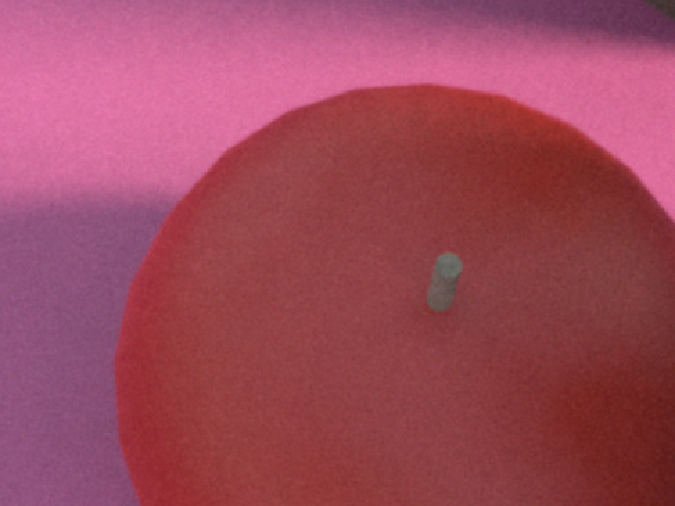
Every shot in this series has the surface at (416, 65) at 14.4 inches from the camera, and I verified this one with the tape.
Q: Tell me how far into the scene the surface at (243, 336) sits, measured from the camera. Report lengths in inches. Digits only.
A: 10.6
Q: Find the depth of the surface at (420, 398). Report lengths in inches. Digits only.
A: 10.3
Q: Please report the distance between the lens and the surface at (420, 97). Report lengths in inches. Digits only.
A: 11.4
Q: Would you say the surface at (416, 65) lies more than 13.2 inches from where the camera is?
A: Yes
